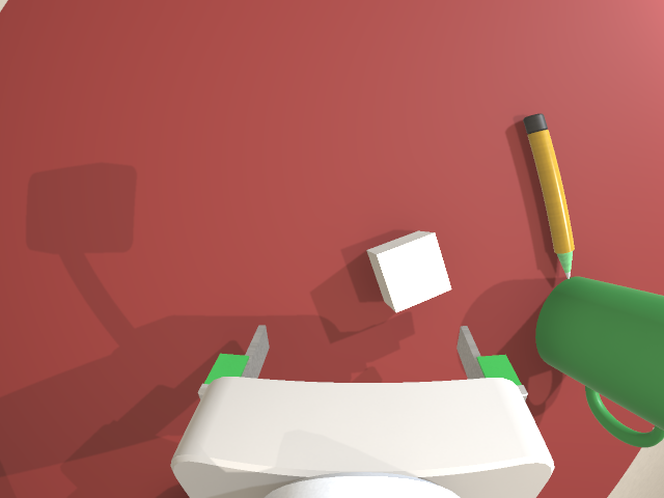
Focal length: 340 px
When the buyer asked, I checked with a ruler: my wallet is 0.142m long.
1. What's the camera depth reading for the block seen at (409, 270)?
0.158m
